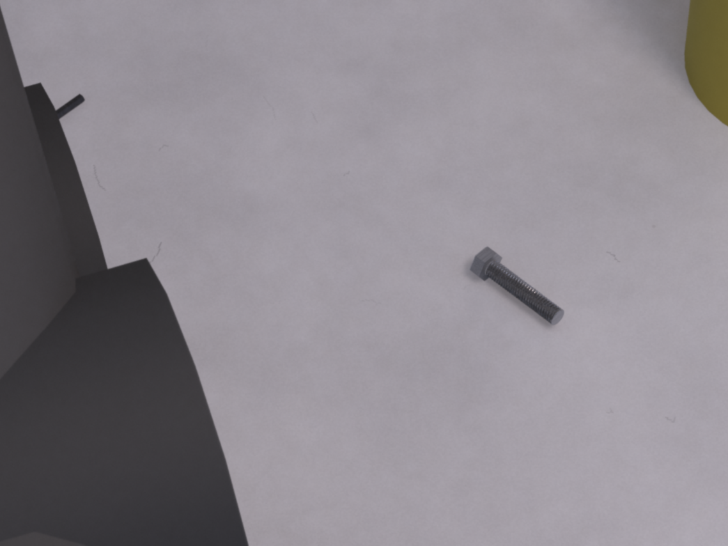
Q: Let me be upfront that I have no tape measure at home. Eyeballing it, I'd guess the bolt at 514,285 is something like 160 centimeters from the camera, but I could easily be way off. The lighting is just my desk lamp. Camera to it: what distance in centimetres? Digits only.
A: 75.6
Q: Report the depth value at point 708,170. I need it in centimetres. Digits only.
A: 79.3
